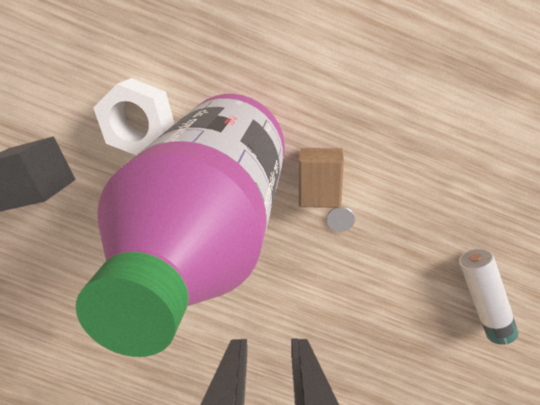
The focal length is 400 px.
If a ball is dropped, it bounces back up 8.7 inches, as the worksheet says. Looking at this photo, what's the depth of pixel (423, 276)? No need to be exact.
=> Around 11 inches
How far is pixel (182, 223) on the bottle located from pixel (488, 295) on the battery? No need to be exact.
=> Around 9 inches
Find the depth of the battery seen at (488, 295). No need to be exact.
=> Around 10 inches
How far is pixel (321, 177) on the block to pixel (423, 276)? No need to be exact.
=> Around 5 inches
